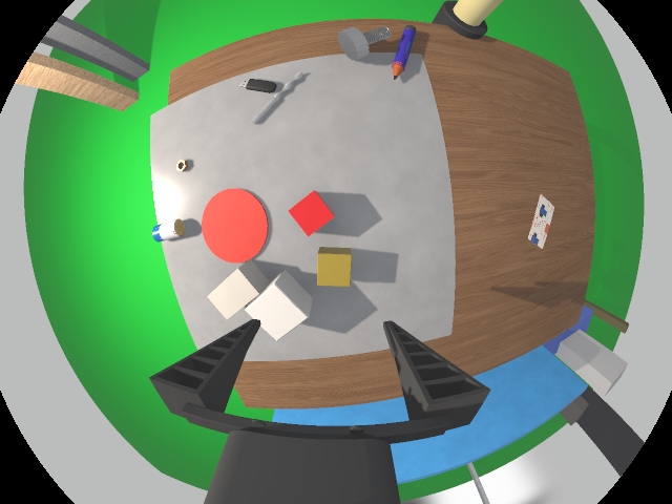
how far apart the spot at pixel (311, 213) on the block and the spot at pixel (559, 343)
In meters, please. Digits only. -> 1.526
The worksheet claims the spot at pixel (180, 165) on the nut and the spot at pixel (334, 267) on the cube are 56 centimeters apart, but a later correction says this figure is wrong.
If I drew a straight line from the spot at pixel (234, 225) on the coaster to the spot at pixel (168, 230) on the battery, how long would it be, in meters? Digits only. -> 0.104
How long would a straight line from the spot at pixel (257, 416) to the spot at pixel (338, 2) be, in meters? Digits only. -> 2.715
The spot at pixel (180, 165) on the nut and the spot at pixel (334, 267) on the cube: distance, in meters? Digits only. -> 0.268
